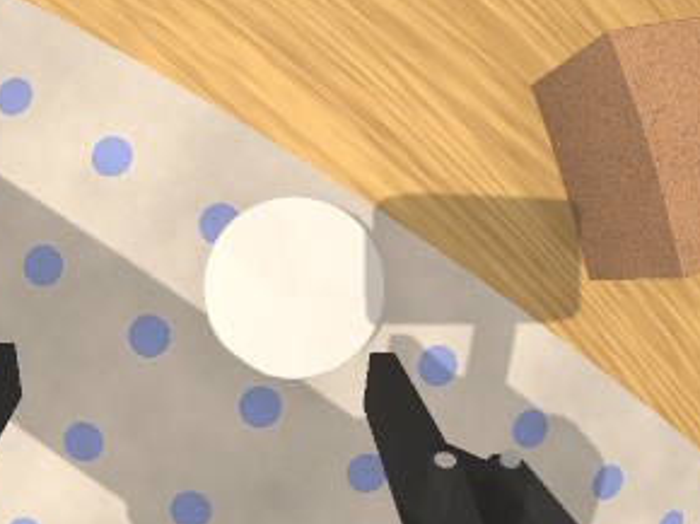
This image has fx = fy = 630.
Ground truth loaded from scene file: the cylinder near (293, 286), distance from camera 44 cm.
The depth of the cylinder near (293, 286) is 44 cm.
